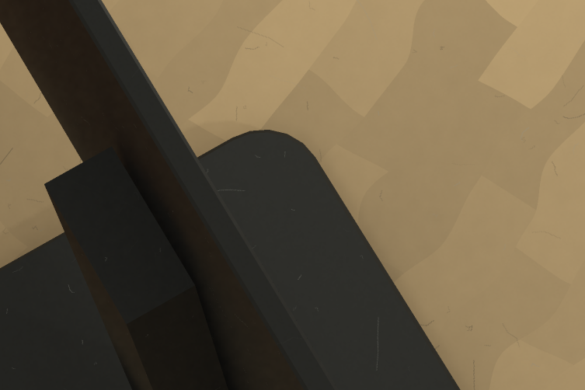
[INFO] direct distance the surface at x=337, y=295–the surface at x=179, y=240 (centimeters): 30.3
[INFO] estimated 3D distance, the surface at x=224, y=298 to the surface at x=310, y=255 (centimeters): 34.7
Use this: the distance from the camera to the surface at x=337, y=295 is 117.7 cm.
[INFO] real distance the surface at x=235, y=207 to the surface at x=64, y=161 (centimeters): 7.5
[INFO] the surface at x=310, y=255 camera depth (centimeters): 118.3
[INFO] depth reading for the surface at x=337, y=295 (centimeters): 117.7
